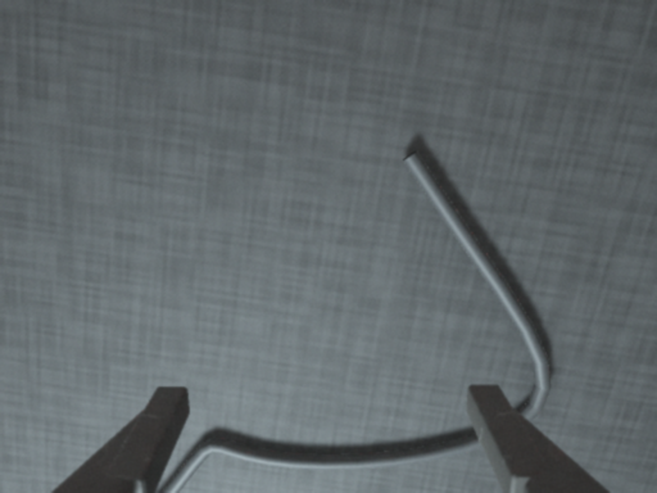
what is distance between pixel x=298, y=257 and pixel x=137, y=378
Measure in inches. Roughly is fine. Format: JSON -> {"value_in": 4}
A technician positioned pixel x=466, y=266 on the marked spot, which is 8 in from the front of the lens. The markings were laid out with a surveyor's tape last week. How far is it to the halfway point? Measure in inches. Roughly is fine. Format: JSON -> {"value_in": 4}
